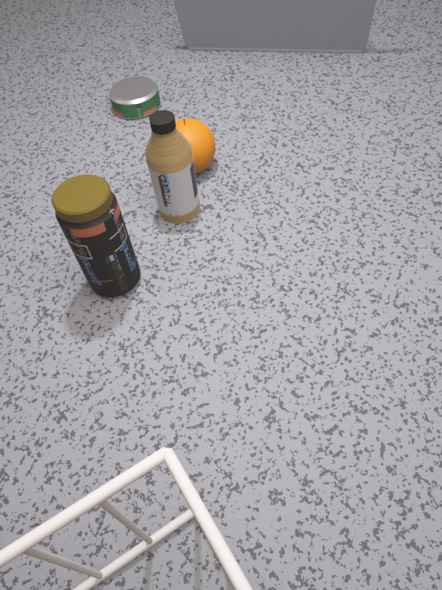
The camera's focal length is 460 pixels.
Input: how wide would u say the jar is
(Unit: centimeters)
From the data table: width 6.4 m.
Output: About 6.4 centimetres, going by the photo. Is 6.4 m a typo?
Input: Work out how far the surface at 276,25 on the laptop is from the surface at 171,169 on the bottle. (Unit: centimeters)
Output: 46.4 centimetres
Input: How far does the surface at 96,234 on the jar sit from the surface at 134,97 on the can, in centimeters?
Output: 39.8 centimetres
